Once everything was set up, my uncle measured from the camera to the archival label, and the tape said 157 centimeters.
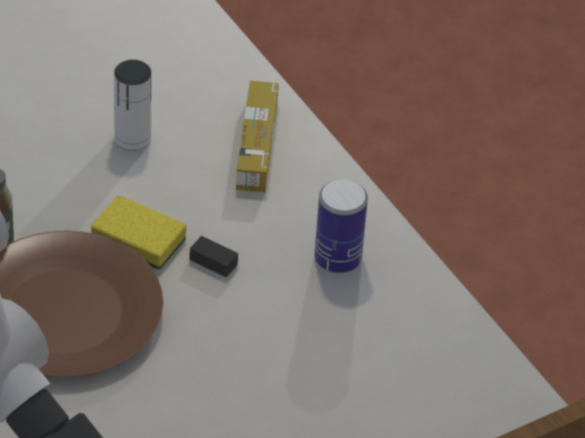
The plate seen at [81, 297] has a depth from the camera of 344 centimeters.
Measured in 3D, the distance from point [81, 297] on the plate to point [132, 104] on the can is 31 centimeters.
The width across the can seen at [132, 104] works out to 5 centimeters.
